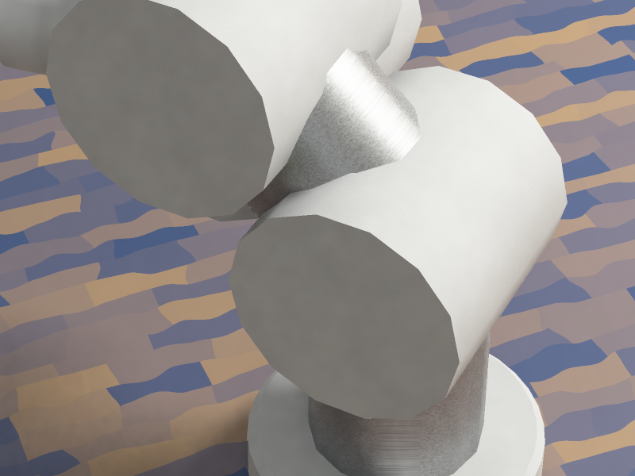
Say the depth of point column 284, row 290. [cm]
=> About 83.7 centimetres.
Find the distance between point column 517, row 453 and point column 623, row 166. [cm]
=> About 28.1 centimetres.
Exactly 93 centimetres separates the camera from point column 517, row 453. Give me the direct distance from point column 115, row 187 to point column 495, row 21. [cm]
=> About 29 centimetres.
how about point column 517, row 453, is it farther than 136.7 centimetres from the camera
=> No.
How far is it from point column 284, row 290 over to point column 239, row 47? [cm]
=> About 11.8 centimetres.
